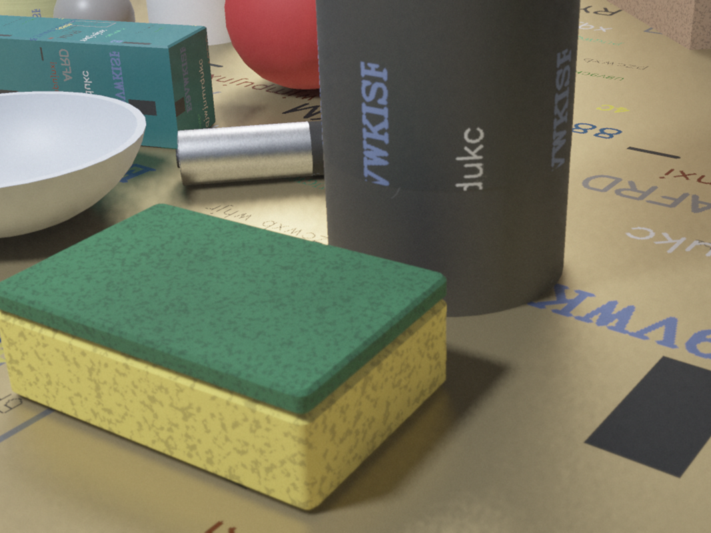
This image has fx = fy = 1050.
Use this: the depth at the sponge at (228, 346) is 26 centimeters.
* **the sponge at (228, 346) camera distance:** 26 centimeters.
